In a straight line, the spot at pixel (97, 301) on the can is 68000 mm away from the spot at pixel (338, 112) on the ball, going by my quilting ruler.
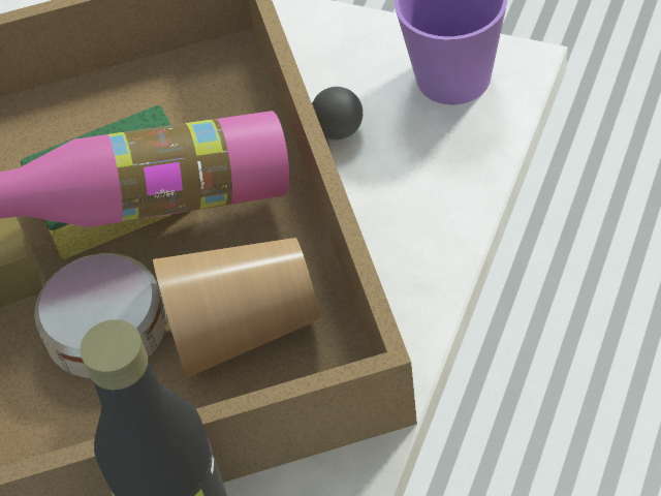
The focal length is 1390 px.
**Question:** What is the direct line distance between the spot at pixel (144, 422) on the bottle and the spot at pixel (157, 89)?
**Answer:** 444 mm

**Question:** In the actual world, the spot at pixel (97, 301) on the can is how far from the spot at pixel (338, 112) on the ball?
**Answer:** I think there's been a mix-up: it looks like 227 mm, not 68000 mm.

